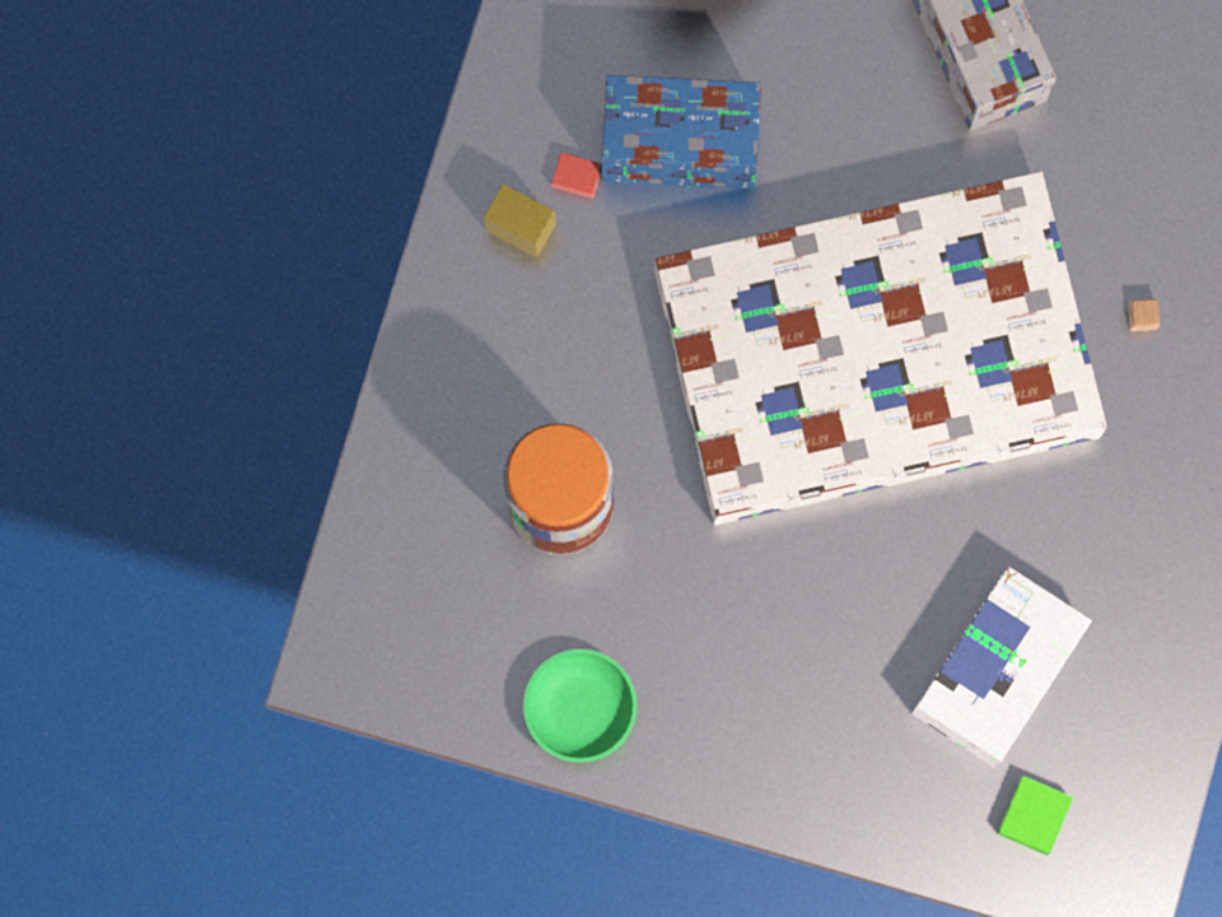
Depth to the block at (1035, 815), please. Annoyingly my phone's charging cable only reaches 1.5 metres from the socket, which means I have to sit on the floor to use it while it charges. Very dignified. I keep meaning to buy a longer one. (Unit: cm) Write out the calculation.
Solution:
Real size ≈ 4.2 cm
Opposite edges: (1010, 805), (1060, 826)
Size in pixels = √((1060 - 1010)² + (826 - 805)²) = 54 px
Focal length ≈ 3760 px
Distance = focal length · real size / size in pixels = 3760 · 4.2 / 54 = 292.4 cm
